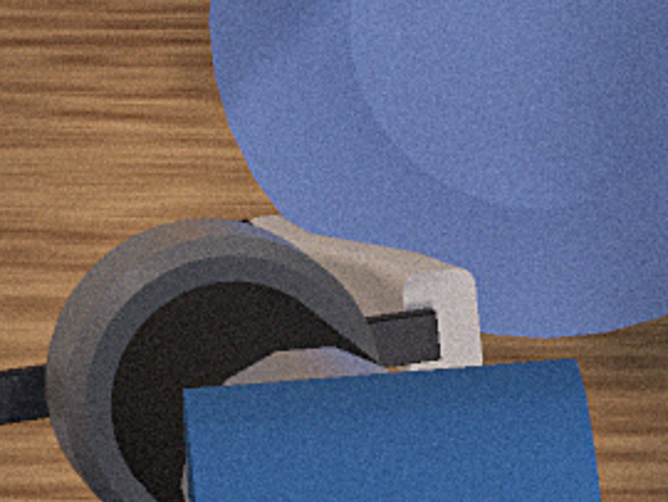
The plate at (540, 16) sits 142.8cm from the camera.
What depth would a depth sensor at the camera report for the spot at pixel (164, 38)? about 142.8cm
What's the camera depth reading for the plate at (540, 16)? 142.8cm
